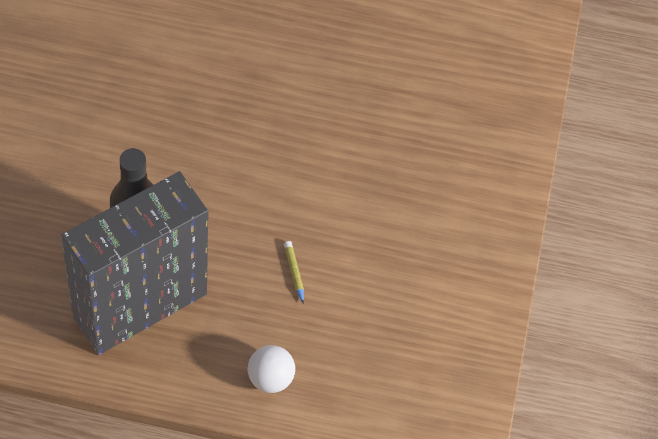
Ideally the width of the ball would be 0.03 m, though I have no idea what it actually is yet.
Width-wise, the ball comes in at 0.05 m.
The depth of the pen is 2.1 m.
